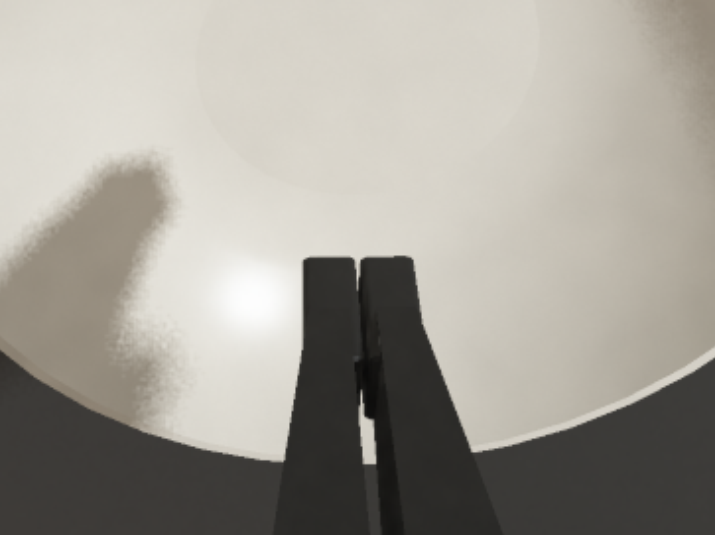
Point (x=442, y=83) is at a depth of 19.2 centimetres.
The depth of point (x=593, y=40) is 18.7 centimetres.
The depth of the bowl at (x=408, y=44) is 18.4 centimetres.
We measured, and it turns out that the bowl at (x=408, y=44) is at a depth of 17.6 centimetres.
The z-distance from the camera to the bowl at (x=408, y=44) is 17.6 centimetres.
